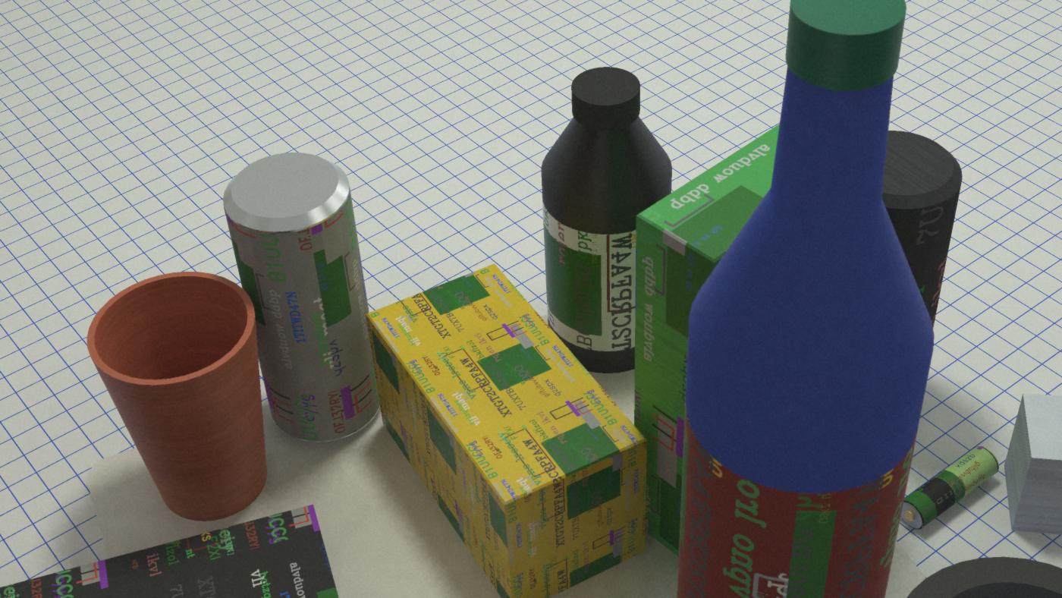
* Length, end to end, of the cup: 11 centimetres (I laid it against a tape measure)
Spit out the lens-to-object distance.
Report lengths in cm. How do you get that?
Real size = 11.0 cm (given)
Opposite edges: (146, 279), (256, 497)
Size in pixels = √((256 - 146)² + (497 - 279)²) = 244 px
Focal length ≈ 1470 px
Distance from the camera = focal length × real size / size in pixels = 1470 × 11.0 / 244 = 66.3 cm
